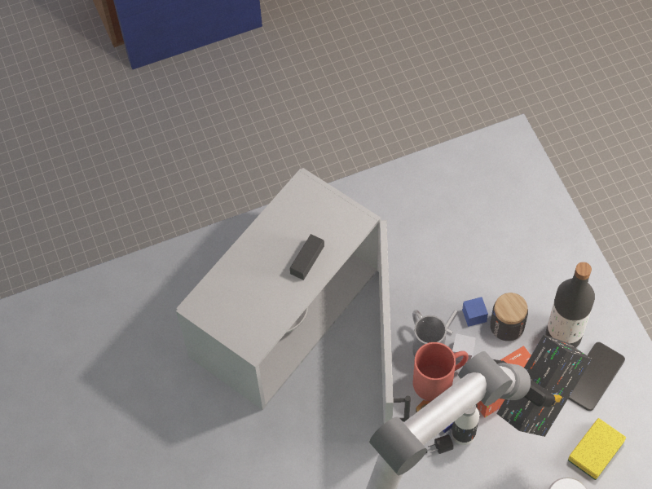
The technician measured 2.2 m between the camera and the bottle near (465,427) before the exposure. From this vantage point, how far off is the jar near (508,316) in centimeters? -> 229
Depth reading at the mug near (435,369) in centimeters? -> 233
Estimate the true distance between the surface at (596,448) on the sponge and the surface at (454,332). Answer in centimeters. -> 31
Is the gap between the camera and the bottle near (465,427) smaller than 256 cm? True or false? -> true
